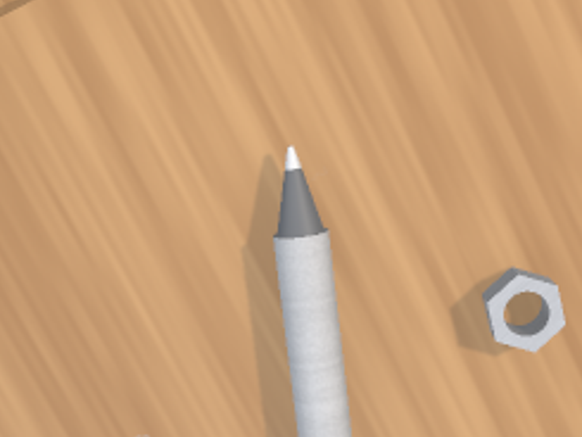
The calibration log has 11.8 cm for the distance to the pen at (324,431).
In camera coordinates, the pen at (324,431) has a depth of 11.8 cm.
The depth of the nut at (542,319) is 11.8 cm.
